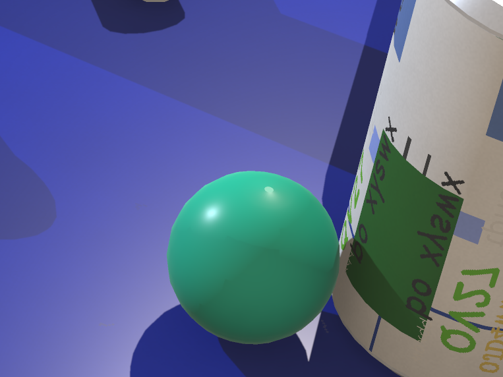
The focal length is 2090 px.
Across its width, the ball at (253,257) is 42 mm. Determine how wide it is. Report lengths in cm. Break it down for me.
Actual span ~ 4.2 cm (your figure)
There's nothing to calculate: the width is 4.2 cm.
